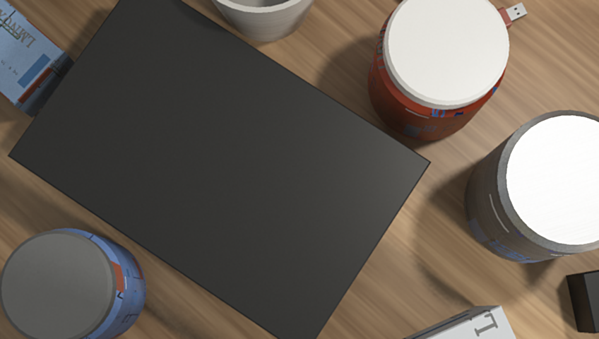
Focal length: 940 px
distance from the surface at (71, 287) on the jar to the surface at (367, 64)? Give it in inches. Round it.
9 inches
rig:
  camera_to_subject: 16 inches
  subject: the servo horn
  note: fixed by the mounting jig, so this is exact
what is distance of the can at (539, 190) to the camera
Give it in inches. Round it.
19 inches
